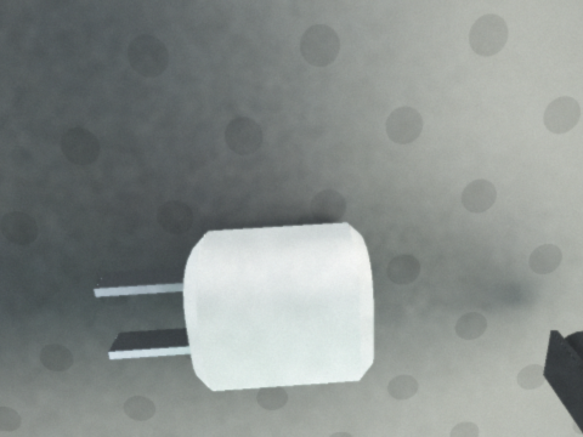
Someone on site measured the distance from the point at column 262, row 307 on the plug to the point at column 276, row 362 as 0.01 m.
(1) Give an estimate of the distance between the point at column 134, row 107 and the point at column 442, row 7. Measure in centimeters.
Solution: 5.6
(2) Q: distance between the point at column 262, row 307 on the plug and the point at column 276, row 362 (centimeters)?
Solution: 1
